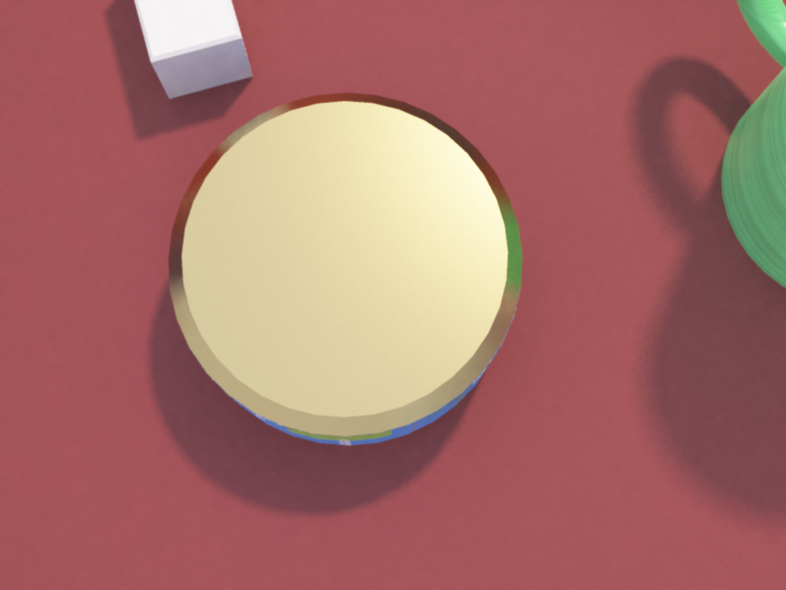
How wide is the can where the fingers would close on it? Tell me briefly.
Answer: 8.4 cm
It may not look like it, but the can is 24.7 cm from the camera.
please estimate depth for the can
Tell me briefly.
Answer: 24.7 cm, as you mentioned.
